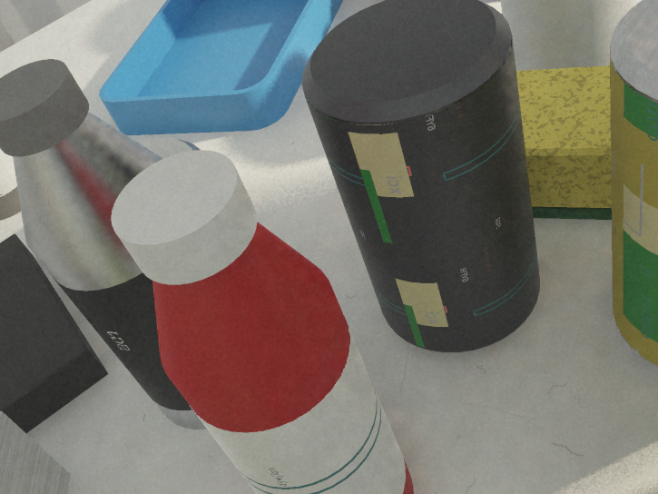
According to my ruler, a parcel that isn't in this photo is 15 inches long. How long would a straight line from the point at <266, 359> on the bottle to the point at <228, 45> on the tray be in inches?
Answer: Just about 15.1 inches.
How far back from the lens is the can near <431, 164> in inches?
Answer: I'd estimate 9 inches.
